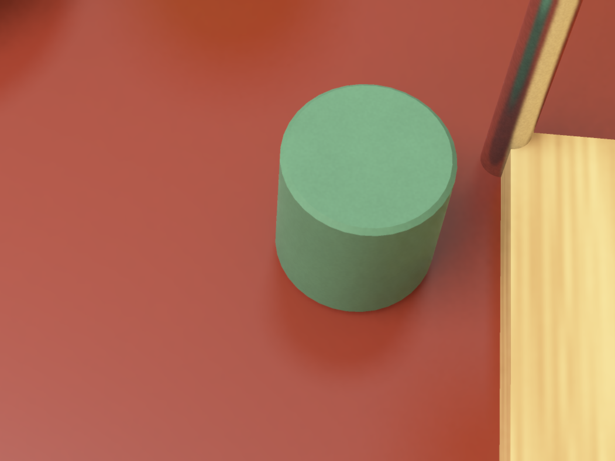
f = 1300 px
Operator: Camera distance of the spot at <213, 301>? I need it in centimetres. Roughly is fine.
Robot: 31cm
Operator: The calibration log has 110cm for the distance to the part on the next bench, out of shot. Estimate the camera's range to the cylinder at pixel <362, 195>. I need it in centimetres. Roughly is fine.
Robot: 28cm
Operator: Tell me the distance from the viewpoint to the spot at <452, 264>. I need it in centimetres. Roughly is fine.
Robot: 32cm
